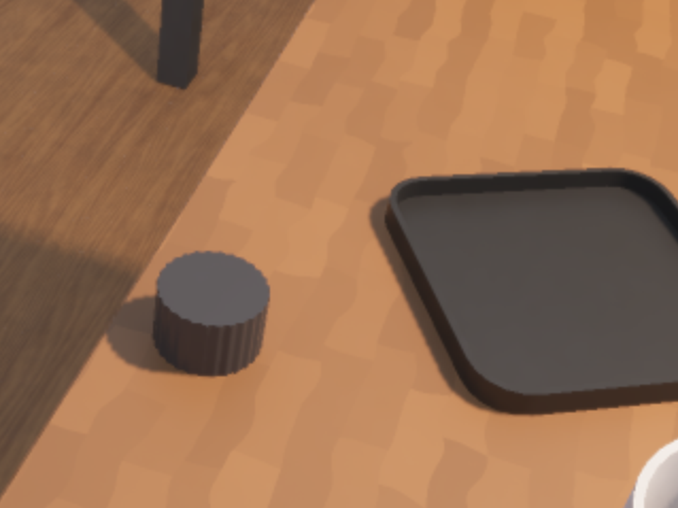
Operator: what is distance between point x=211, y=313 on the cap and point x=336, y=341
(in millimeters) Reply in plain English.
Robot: I get 67 mm.
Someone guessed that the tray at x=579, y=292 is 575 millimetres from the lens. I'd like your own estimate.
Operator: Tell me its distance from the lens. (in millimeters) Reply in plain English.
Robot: Close to 569 mm.
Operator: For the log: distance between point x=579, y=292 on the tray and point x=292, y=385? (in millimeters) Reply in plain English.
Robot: Looks like 155 mm.
